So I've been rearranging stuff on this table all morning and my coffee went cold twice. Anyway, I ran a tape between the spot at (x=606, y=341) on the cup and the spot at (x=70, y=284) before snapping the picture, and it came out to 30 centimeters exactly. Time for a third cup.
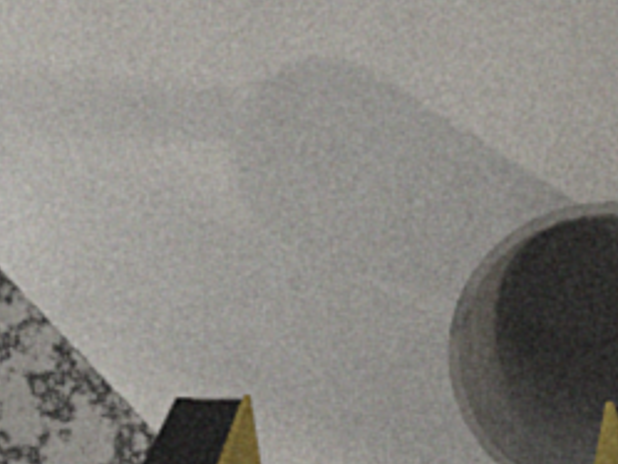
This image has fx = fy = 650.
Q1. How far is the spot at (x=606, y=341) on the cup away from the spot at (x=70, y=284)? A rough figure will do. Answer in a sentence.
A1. The distance from the spot at (x=606, y=341) on the cup to the spot at (x=70, y=284) is 30 centimeters.

